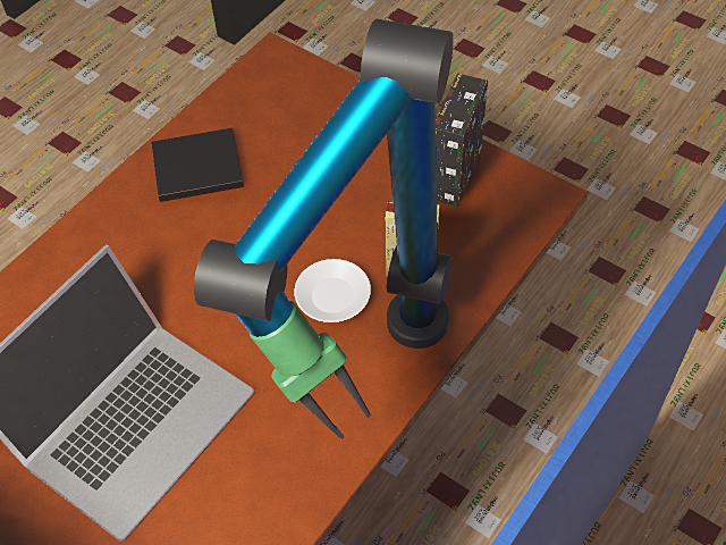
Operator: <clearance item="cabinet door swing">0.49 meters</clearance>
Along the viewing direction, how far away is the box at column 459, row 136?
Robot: 1.89 meters, roughly.
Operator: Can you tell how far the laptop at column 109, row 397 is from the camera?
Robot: The depth is 1.81 meters.
